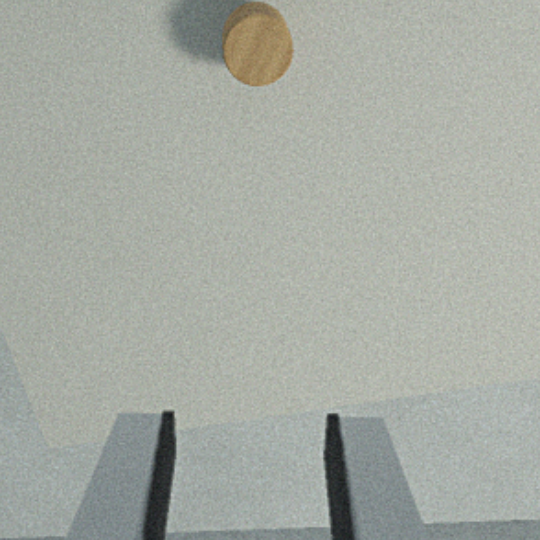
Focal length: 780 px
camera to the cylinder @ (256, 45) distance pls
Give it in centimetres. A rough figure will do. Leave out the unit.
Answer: 35
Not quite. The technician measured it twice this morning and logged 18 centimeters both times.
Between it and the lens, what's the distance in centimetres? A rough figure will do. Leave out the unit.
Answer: 18
